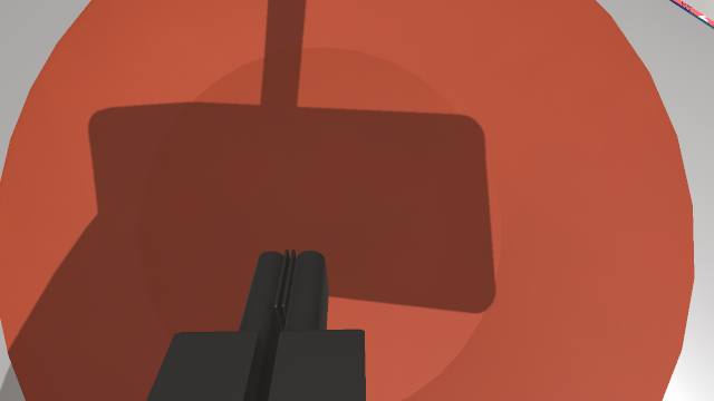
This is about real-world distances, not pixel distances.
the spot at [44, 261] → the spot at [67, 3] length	12.2 cm
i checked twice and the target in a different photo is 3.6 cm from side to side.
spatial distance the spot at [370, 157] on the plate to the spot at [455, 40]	5.5 cm
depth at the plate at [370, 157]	14.7 cm
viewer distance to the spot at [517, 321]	13.2 cm
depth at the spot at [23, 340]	14.9 cm
